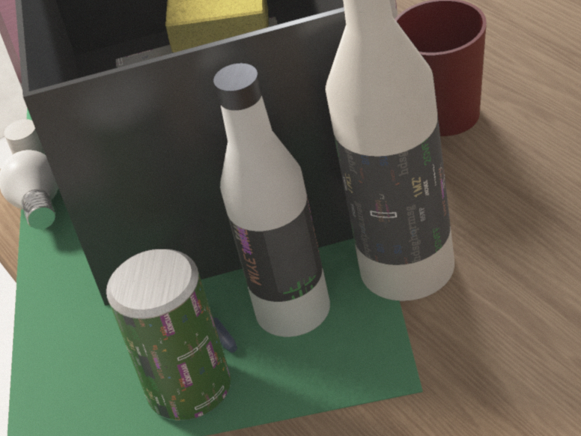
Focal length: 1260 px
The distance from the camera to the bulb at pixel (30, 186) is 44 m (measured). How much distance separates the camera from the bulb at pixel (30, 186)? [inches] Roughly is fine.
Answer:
That 44 m doesn't fit this picture. I'd estimate 44 in.
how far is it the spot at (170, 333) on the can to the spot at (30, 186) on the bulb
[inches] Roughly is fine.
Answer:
Approximately 12 in
